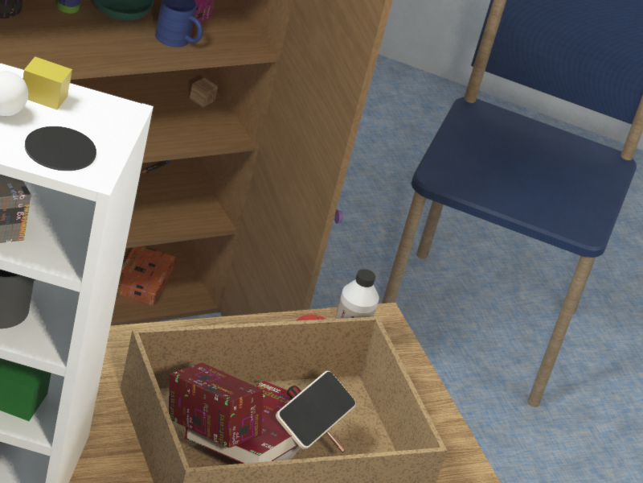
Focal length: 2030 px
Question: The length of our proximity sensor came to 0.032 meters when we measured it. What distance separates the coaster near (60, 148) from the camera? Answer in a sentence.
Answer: That's 2.53 meters.

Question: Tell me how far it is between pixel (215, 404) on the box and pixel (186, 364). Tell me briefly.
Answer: Around 0.22 meters, point to point.

